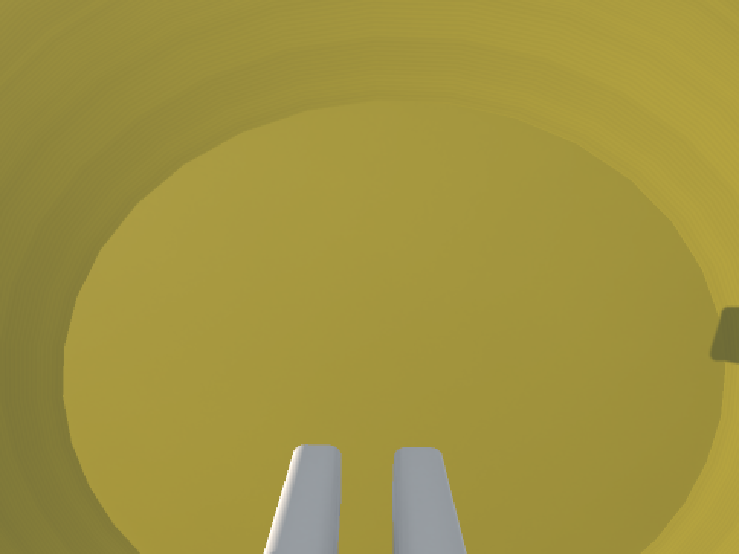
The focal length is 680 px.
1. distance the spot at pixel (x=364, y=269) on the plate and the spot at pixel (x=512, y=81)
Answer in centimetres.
~4 cm
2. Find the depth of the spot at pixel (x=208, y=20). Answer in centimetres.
~9.7 cm
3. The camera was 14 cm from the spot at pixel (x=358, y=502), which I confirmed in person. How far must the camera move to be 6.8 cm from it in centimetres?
7.2 cm
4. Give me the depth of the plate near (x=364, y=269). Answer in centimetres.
~11.8 cm
